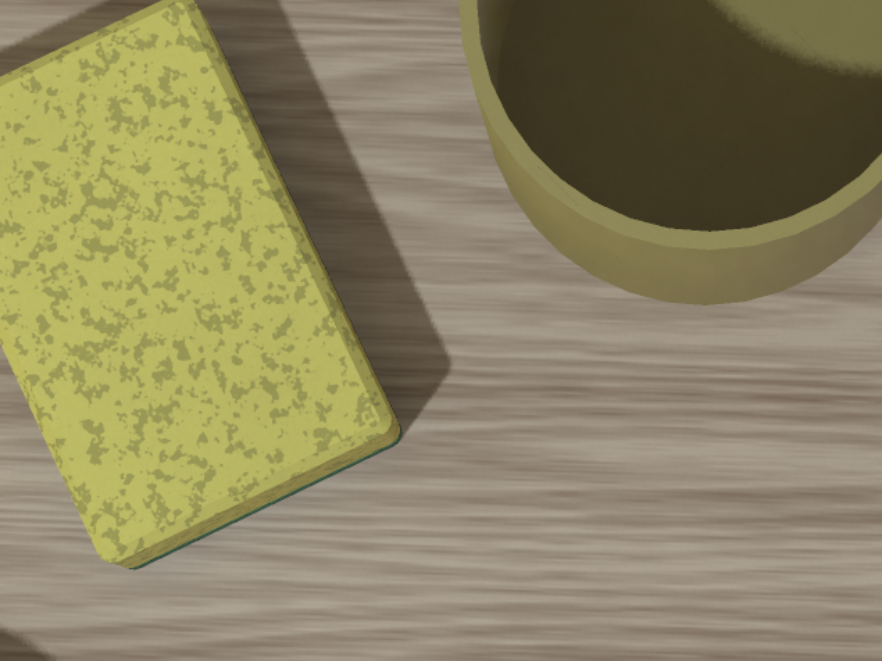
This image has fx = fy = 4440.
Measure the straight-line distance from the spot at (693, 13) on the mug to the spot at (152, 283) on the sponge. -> 4.5 inches.
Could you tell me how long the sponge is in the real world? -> 3.5 inches.
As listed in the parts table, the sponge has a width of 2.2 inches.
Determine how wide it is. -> 2.2 inches.
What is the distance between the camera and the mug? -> 31.7 inches.
